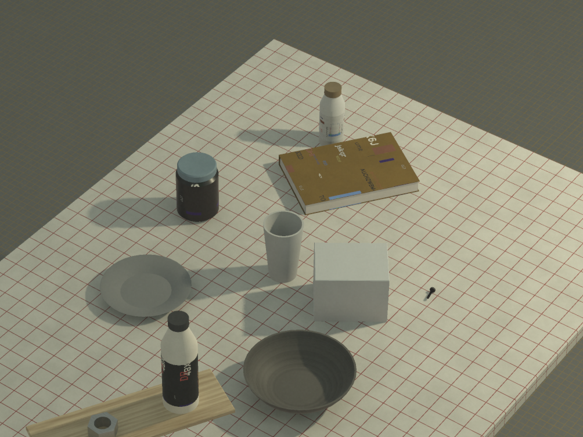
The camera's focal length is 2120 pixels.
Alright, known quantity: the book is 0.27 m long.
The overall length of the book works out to 0.27 m.
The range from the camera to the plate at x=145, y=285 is 4.4 m.
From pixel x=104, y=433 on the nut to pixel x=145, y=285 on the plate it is 0.63 m.
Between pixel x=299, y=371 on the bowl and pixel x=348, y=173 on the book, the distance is 0.6 m.
